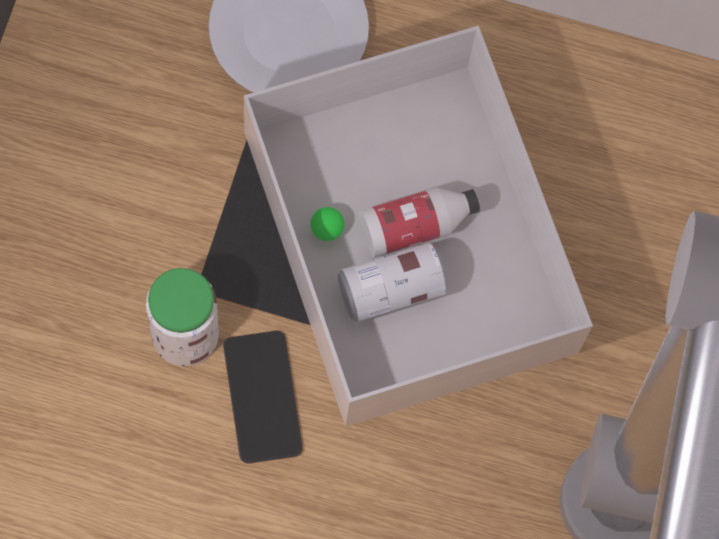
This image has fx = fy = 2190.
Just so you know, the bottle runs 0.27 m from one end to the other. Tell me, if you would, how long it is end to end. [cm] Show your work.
Actual size = 27.0 cm, as given
Answer: 27.0 cm
